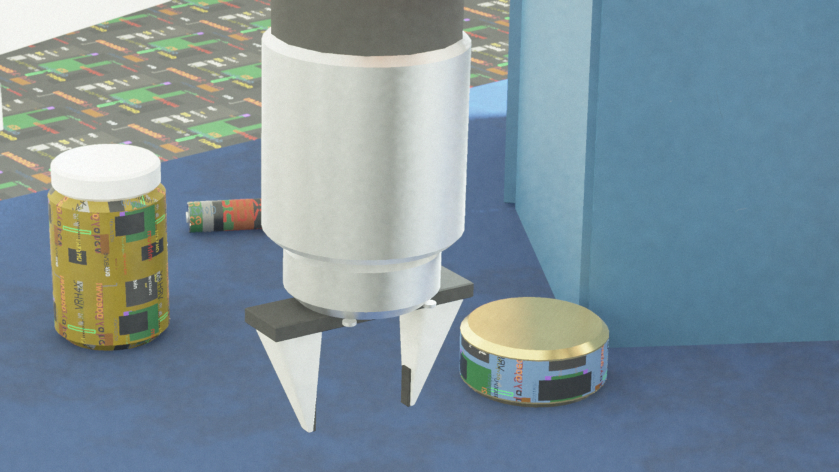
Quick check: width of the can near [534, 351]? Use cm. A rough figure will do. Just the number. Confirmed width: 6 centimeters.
6
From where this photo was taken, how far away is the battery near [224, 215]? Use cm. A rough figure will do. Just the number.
101
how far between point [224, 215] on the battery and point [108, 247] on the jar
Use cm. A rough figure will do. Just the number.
15
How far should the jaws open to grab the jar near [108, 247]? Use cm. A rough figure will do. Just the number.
5
